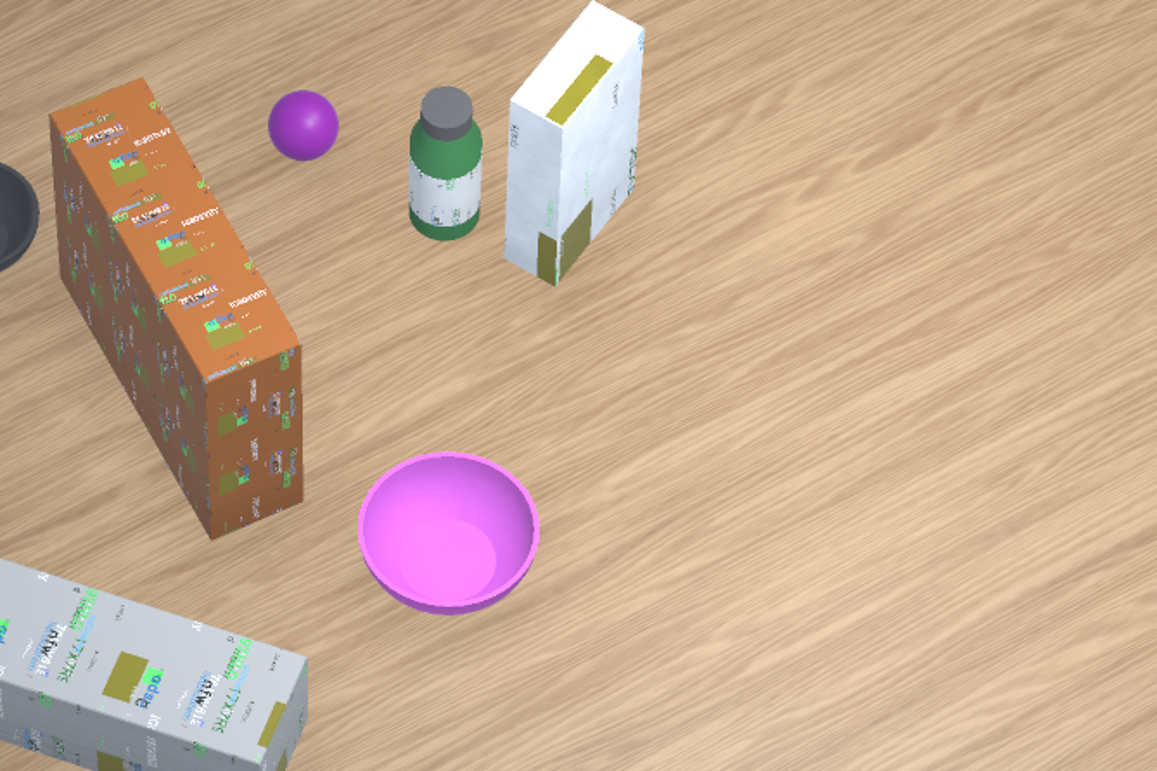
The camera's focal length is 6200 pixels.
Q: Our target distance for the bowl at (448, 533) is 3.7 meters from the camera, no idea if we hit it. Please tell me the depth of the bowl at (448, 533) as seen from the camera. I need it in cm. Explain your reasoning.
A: Physical size ≈ 10.2 cm
Edge pixels: (358, 533), (538, 533)
Size in pixels = 538 - 358 = 180 px
Depth = focal length * physical size / size in pixels = 6200 * 10.2 / 180 = 351.3 cm
